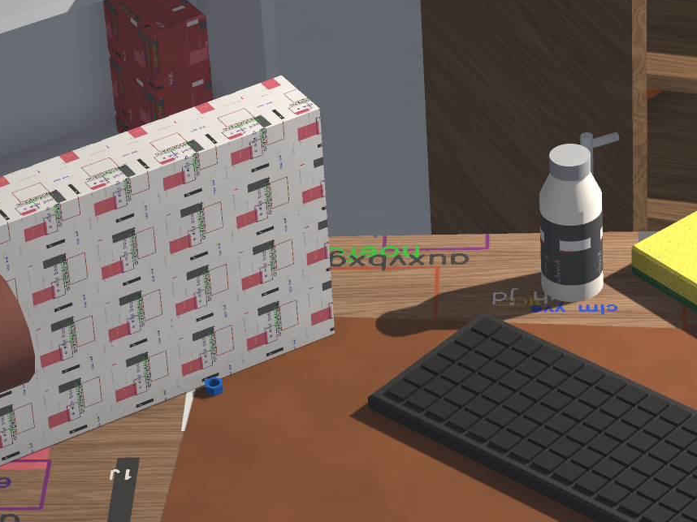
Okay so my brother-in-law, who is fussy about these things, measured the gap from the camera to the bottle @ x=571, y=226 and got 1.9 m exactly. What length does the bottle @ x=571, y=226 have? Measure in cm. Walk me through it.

Depth ≈ 190.0 cm, as given
Edges: (571, 144), (571, 301)
Apparent span = 301 − 144 = 157 px
Focal length ≈ 3480 px
Actual span = depth × apparent span ÷ focal length = 190.0 × 157 ÷ 3480 = 8.6 cm
